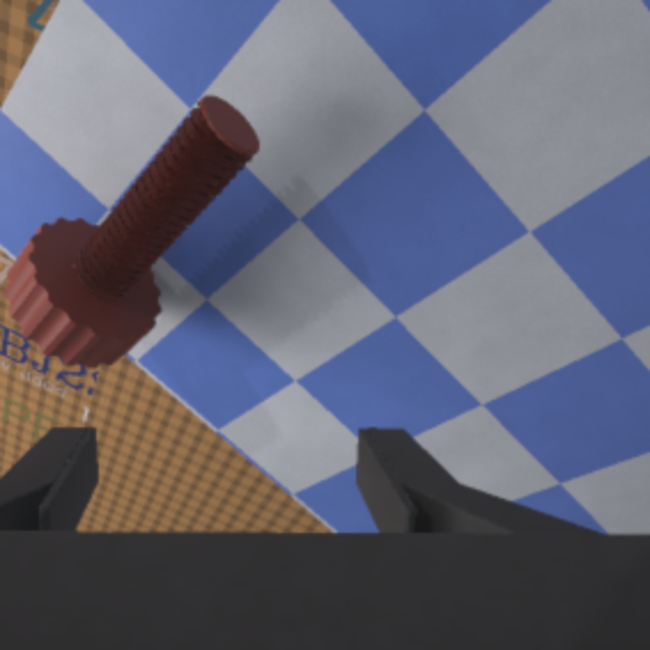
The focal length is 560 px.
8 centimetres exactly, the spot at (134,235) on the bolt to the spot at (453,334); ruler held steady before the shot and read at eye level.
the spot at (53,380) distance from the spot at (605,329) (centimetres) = 15
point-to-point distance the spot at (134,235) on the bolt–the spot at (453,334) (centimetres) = 8
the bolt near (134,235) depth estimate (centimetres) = 11
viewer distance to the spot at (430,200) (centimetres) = 13
